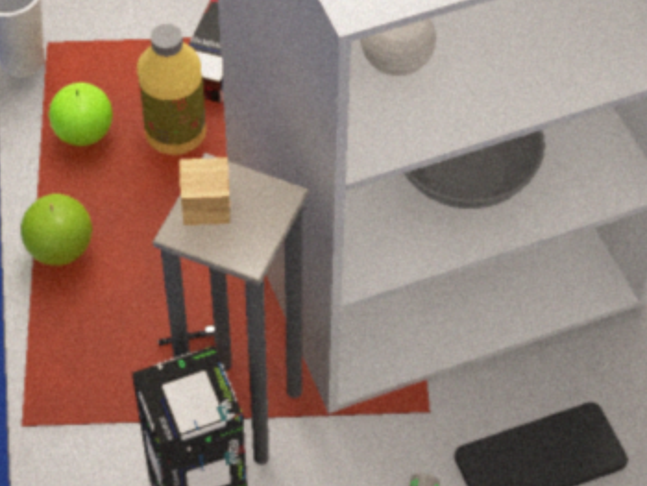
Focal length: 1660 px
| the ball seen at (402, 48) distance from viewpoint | 122 centimeters |
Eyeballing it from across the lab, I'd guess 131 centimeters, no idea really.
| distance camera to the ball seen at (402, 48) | 122 centimeters |
